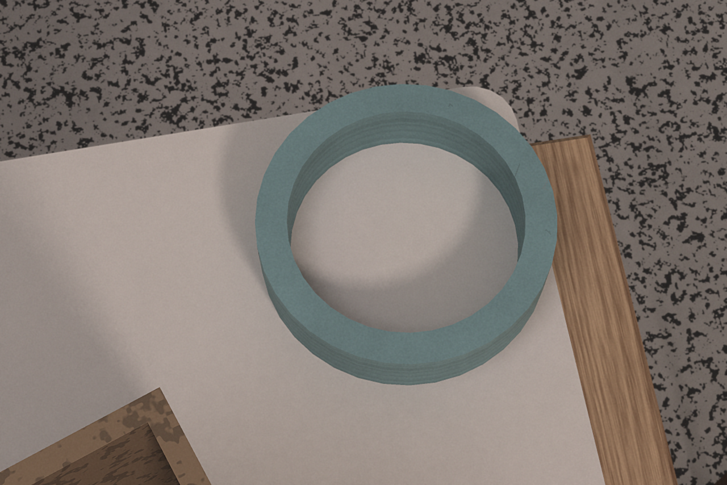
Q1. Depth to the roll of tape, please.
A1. 0.473 metres

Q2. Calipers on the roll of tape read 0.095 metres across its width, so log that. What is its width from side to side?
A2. 0.095 metres

